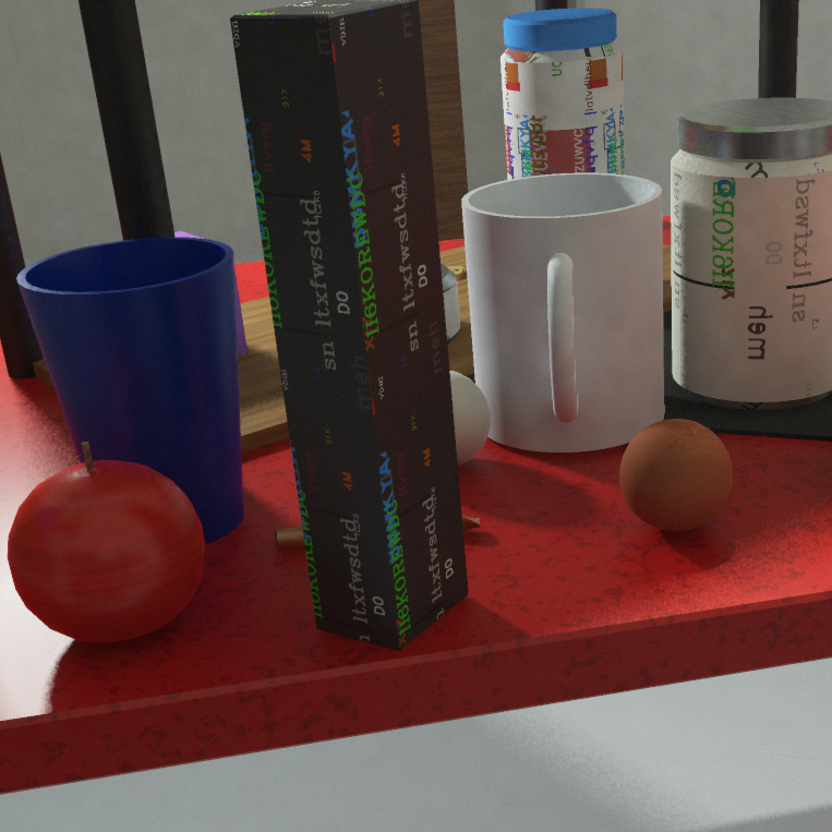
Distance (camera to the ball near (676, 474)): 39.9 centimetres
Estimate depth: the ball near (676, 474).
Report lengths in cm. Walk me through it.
Depth ≈ 39.9 cm (given)
Answer: 39.9 cm
